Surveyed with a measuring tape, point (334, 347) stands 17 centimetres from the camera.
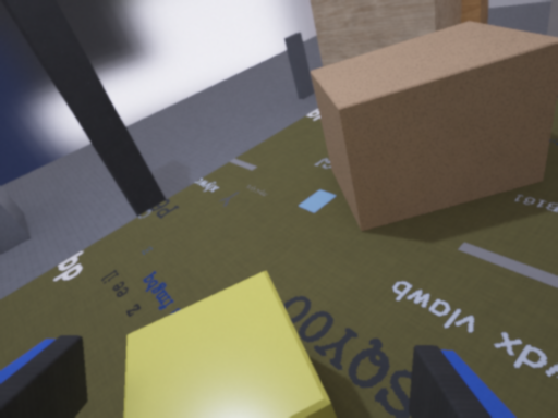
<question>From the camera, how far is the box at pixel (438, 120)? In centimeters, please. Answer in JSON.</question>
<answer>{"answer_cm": 19.3}</answer>
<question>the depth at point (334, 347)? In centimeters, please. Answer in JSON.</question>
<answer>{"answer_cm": 17}</answer>
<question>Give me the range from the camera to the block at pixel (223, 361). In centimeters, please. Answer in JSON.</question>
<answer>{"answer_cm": 11.2}</answer>
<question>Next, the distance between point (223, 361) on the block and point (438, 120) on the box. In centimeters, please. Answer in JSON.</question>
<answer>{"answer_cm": 16.5}</answer>
